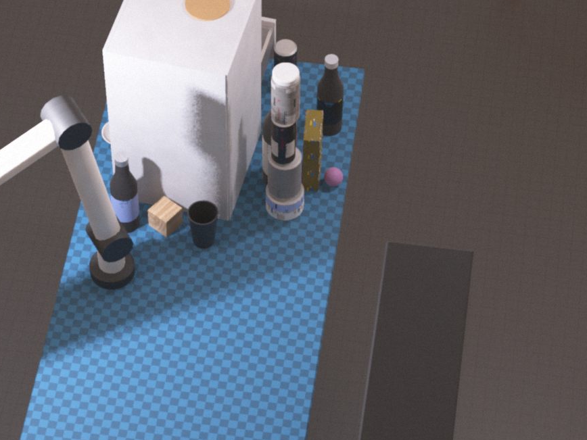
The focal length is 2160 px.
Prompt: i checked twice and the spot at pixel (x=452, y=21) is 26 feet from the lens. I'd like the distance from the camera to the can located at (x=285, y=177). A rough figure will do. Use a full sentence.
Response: The camera sees the can located at (x=285, y=177) at a depth of 20 feet.

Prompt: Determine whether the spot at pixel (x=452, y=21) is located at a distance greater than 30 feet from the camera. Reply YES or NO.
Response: NO

